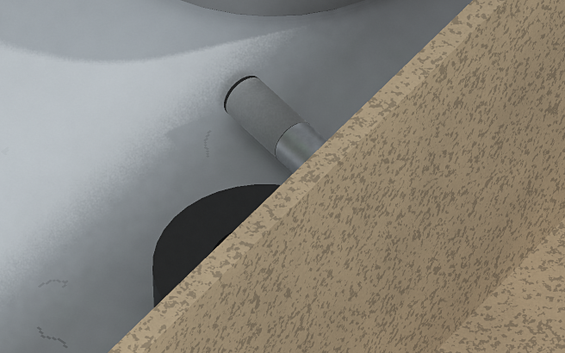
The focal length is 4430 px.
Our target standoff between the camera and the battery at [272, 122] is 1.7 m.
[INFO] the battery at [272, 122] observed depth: 1.3 m
